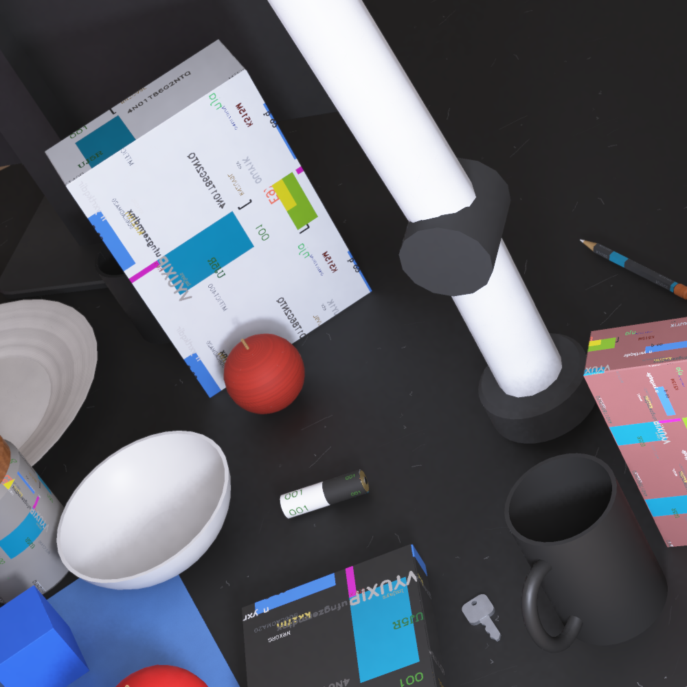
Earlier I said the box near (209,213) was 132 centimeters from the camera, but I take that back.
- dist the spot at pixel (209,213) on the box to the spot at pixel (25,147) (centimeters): 30
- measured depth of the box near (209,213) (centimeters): 147
